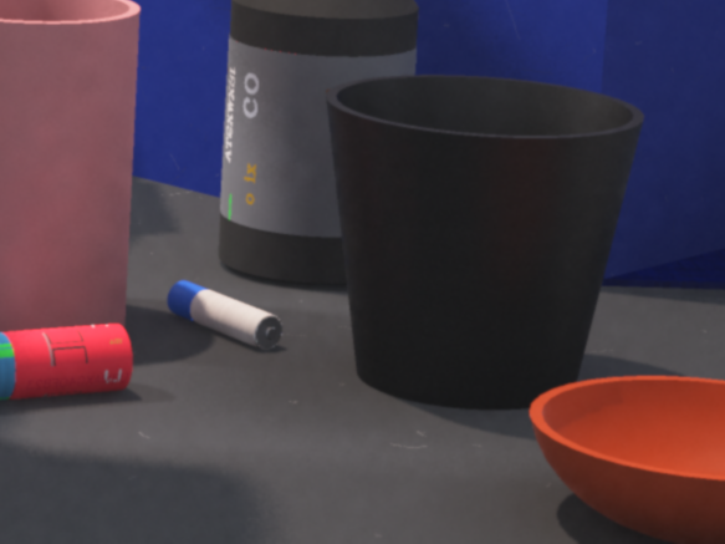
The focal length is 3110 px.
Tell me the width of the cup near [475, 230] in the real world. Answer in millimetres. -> 74
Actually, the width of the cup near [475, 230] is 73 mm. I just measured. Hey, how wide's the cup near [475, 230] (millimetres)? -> 73
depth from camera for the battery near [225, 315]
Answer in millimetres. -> 900
